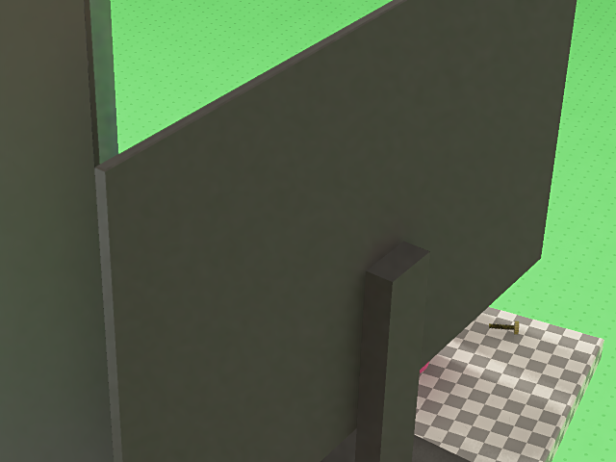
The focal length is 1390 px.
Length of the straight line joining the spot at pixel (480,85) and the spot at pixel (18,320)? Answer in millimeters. 433 mm
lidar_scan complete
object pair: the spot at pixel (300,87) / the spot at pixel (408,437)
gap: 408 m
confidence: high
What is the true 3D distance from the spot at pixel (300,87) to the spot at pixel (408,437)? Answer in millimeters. It looks closer to 408 mm, so I'd double-check that 408 m.
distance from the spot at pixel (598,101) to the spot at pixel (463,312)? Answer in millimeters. 2347 mm
